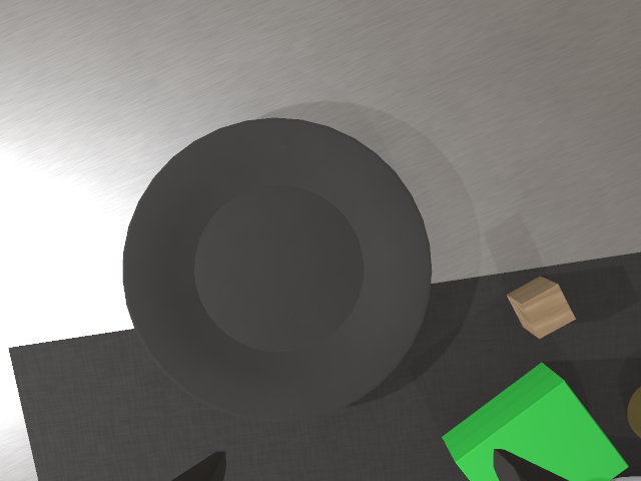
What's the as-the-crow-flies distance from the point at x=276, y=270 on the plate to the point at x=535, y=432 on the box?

23.1 centimeters

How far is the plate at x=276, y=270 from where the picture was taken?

44.1 centimeters

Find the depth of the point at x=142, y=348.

45 centimeters

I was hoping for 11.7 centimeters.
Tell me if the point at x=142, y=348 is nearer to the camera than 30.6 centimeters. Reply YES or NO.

NO

